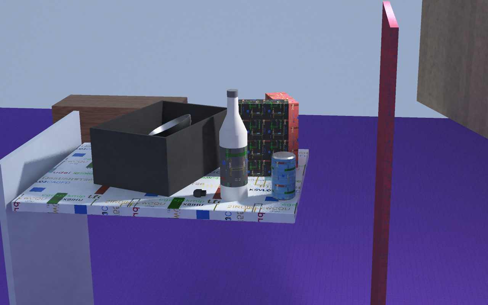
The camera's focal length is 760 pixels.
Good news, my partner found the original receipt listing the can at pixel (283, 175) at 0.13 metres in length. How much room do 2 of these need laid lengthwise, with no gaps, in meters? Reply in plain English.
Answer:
Going by the figure you gave, it's 0.26 metres.
